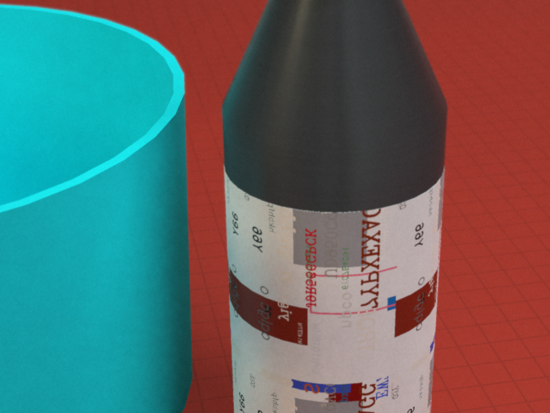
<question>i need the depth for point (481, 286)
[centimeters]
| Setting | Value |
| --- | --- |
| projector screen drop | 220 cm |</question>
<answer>39.9</answer>
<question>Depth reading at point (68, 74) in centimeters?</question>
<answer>38.3</answer>
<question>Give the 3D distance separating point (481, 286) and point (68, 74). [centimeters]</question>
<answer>16</answer>
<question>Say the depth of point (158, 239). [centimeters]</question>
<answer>29.7</answer>
